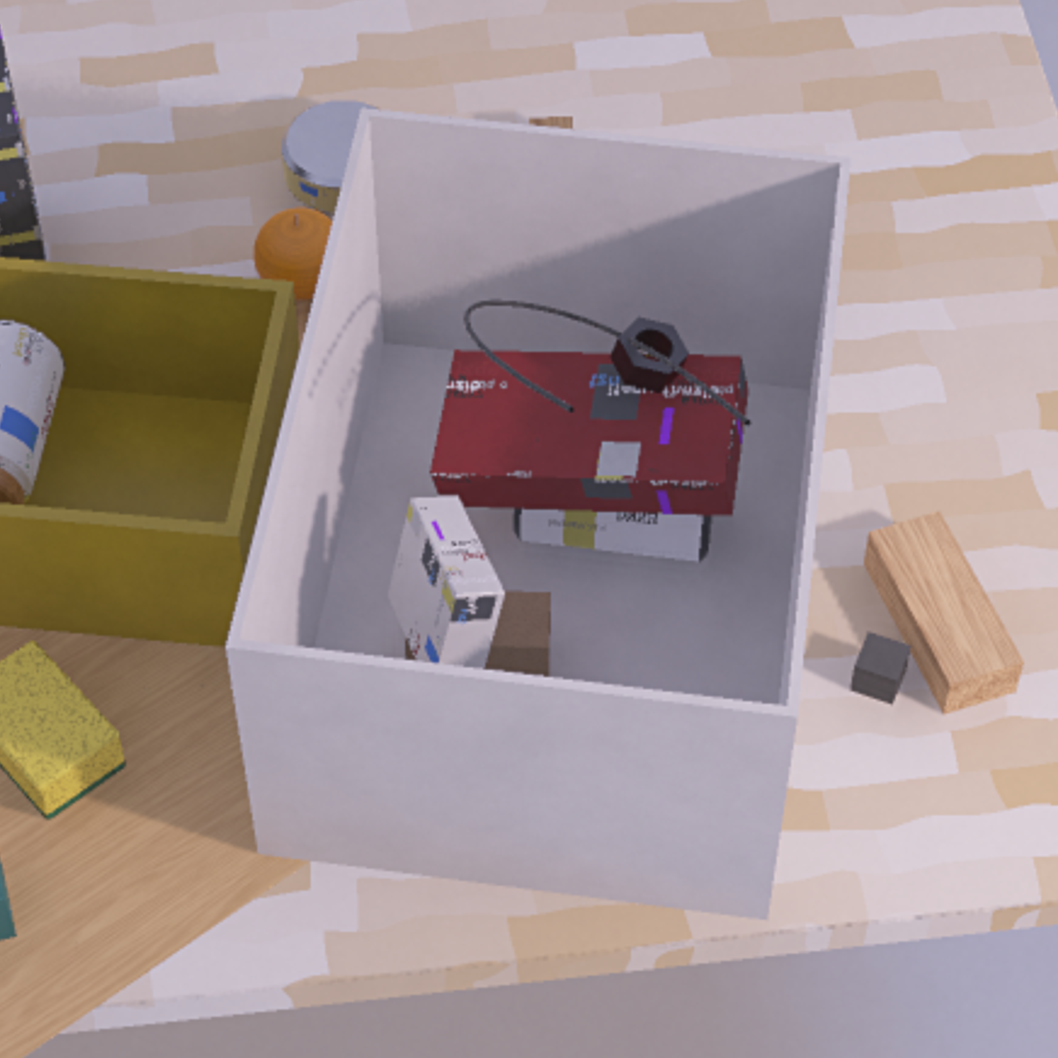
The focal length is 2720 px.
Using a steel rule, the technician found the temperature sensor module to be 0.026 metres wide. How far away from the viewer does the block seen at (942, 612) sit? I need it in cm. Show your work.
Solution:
True size ≈ 5.8 cm
Edge pixels: (900, 634), (984, 589)
Size in the image = √((984 - 900)² + (634 - 589)²) = 95 px
Depth = focal length × true size / size in the image = 2720 × 5.8 / 95 = 166.1 cm
